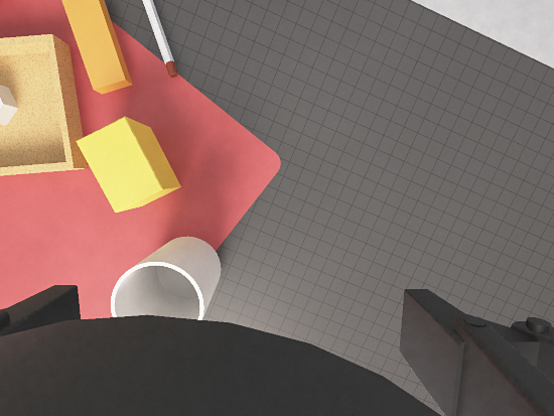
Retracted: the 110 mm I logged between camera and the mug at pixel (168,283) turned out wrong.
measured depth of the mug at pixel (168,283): 354 mm
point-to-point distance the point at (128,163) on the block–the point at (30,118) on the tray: 150 mm
